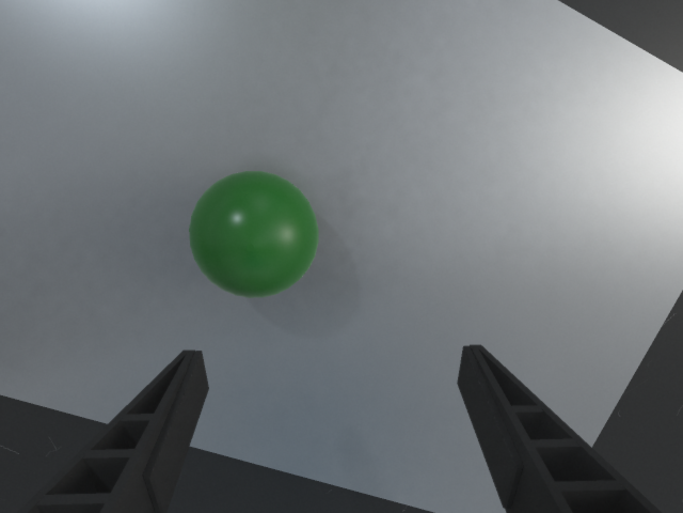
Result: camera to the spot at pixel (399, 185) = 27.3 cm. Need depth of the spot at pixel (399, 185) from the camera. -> Depth: 27.3 cm.
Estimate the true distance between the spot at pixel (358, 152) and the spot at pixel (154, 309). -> Straight line: 16.4 cm.
